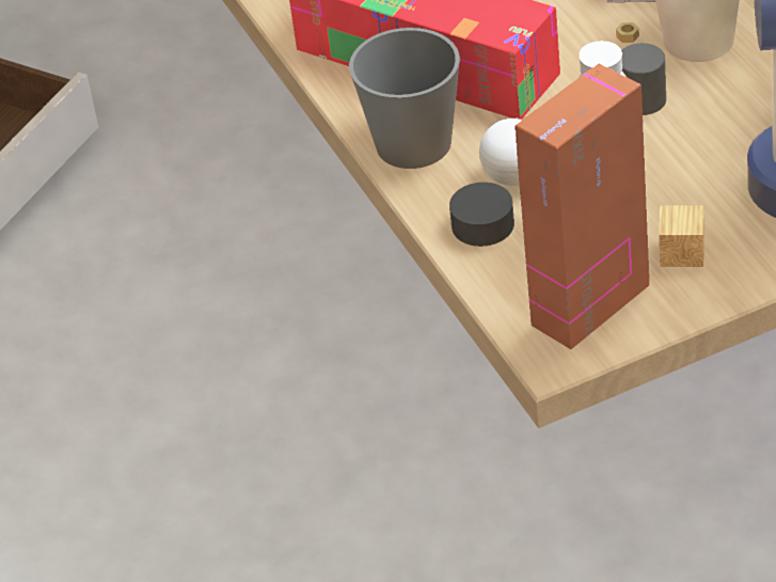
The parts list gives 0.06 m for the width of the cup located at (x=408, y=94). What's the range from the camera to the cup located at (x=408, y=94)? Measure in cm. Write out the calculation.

Physical size = 6.0 cm (from the question)
Edges: (359, 98), (455, 98)
Apparent size = 455 - 359 = 96 px
Focal length ≈ 2660 px
Distance from the camera = focal length × physical size / apparent size = 2660 × 6.0 / 96 = 166.2 cm
